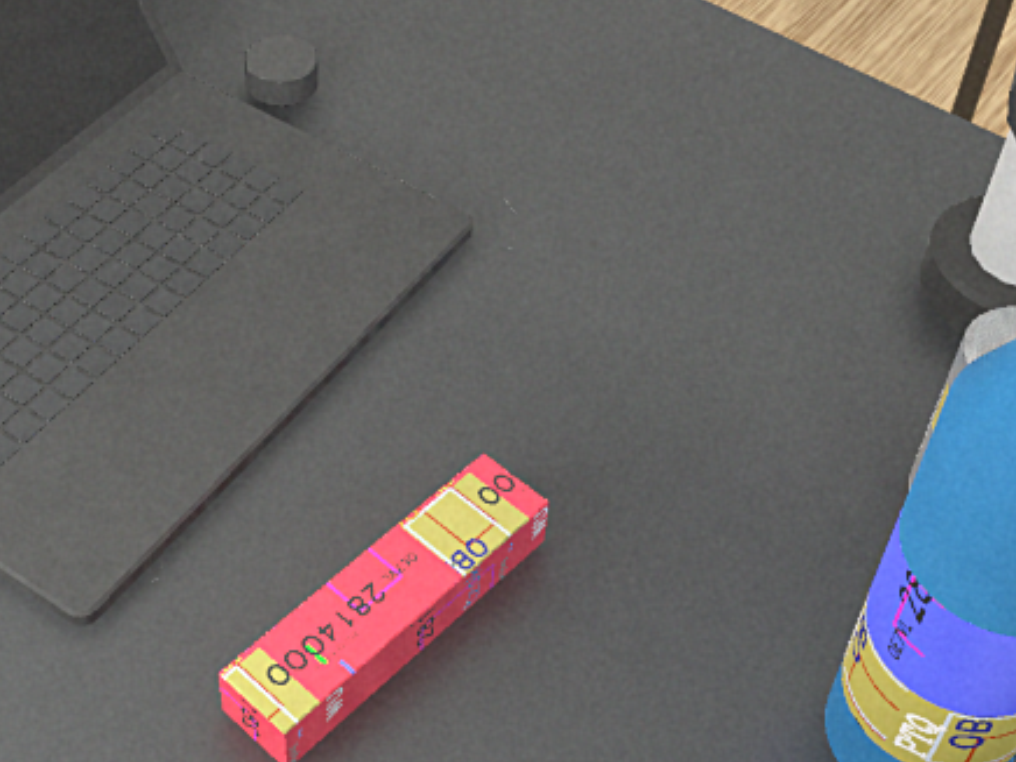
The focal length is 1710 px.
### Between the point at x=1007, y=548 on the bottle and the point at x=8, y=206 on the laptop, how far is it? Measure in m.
0.632 metres

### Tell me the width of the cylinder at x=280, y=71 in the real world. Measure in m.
0.047 metres

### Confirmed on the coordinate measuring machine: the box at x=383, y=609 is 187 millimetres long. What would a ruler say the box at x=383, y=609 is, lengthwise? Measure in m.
0.187 metres

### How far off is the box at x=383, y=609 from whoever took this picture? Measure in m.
0.821 metres

